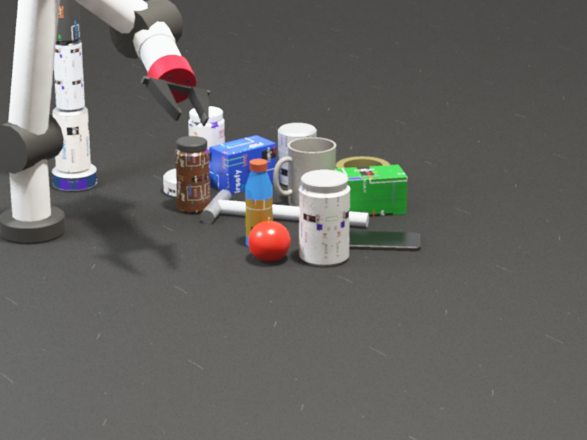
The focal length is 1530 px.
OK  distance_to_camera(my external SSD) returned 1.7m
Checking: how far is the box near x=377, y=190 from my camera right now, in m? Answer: Looks like 2.8m.
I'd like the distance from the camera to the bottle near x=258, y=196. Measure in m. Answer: It's 2.64m away.
